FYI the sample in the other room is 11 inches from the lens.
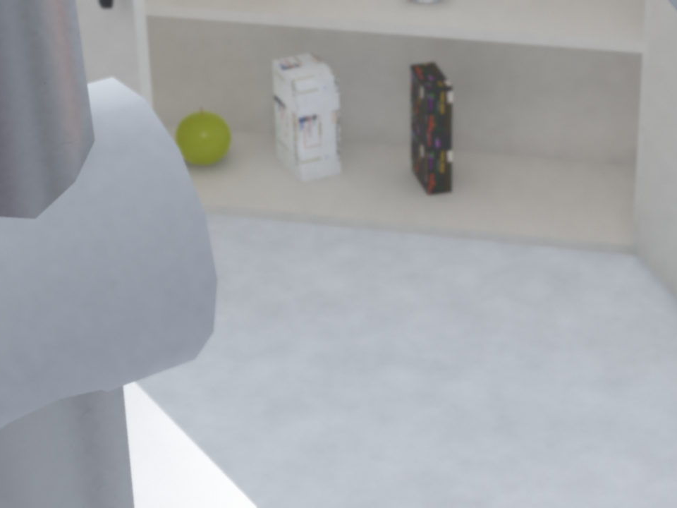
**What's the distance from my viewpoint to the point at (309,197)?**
110.7 inches

